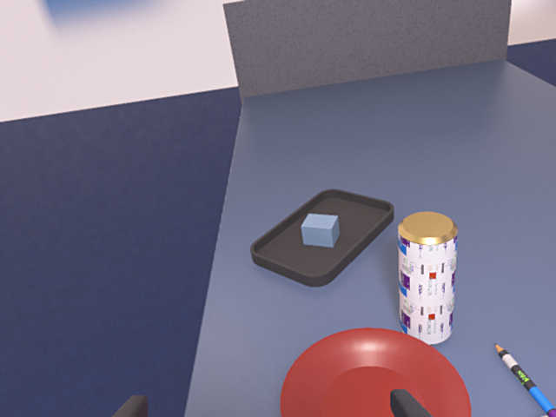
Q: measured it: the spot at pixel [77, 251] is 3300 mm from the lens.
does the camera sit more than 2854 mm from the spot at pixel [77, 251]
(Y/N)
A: Y.
